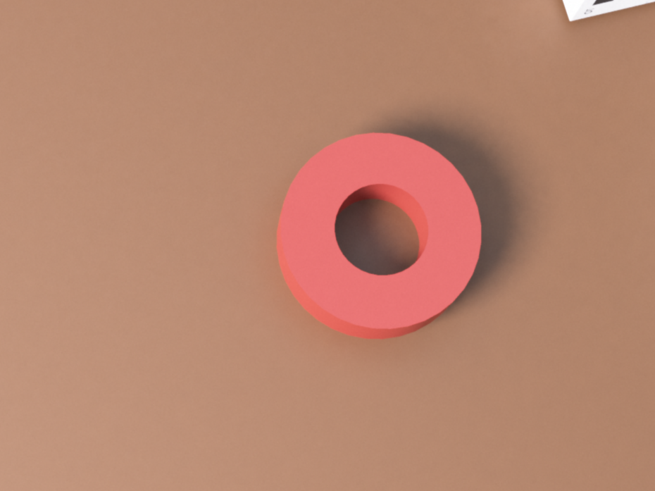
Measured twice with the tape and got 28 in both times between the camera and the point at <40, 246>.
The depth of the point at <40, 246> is 28 in.
